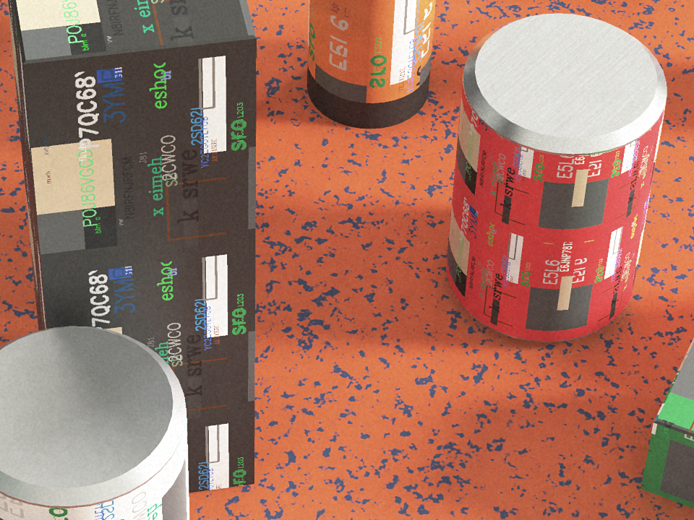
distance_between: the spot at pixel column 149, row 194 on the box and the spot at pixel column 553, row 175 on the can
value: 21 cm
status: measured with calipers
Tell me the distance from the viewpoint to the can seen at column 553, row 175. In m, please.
approx. 1.09 metres
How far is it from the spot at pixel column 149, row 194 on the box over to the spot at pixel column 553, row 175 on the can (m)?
0.21 metres
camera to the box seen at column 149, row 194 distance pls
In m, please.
approx. 0.965 metres
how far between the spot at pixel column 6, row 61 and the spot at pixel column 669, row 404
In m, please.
approx. 0.42 metres
